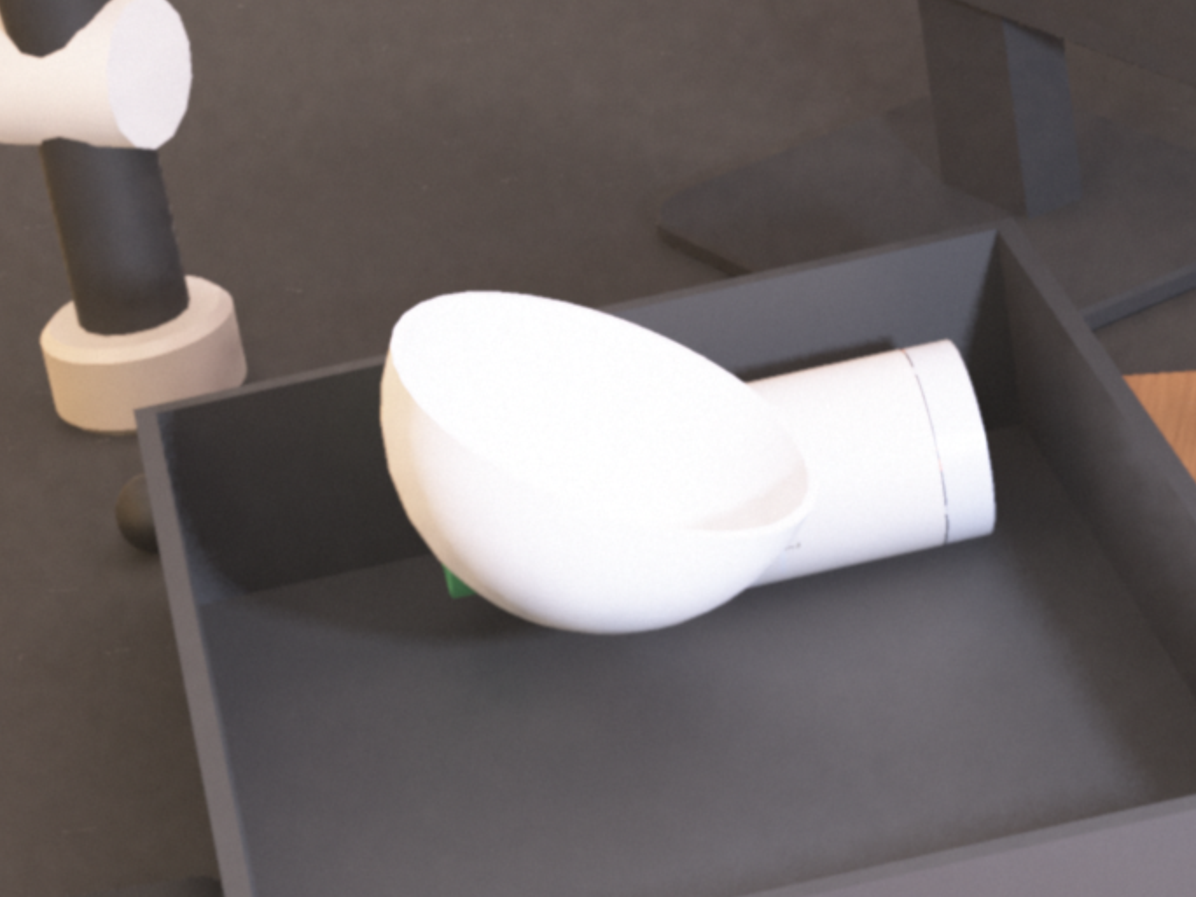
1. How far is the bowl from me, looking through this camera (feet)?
4.8
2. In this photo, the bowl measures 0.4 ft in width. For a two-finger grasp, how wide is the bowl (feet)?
0.4
